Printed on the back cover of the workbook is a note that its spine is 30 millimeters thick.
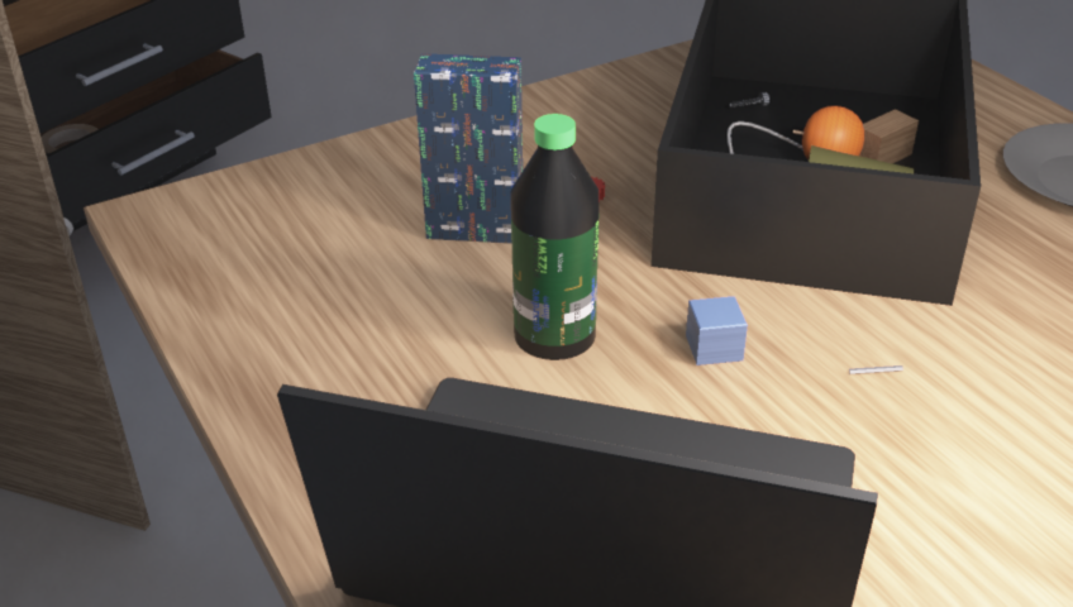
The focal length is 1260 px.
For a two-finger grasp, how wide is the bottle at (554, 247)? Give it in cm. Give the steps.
Depth ≈ 96.7 cm
Endpoints: (511, 237), (597, 237)
Apparent size = 597 - 511 = 86 px
Actual size = depth · apparent size / focal length = 96.7 · 86 / 1260 = 6.6 cm
